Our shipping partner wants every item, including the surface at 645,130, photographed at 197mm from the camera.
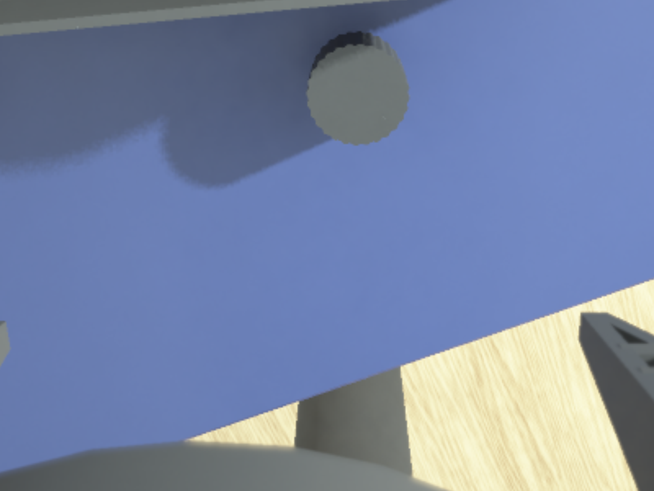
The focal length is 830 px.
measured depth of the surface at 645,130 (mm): 262
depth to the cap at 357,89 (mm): 233
